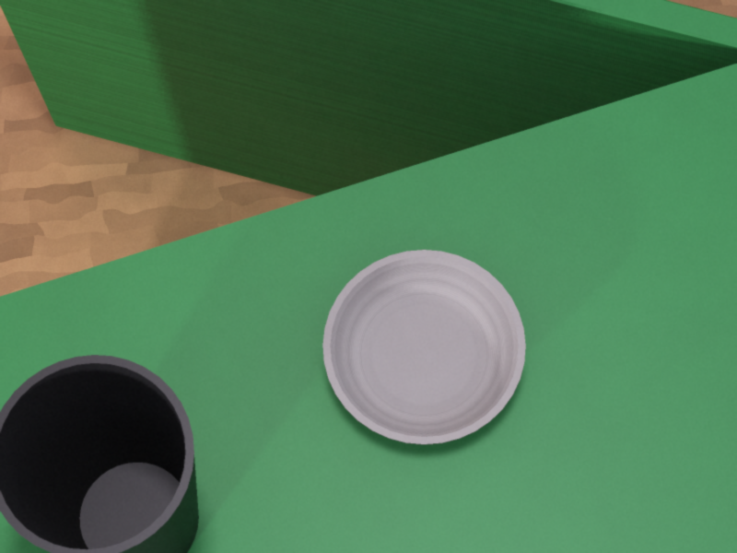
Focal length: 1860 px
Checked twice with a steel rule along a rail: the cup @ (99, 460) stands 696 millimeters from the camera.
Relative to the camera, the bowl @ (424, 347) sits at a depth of 722 millimeters.
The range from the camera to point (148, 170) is 1089 millimeters.
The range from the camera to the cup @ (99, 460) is 696 millimeters.
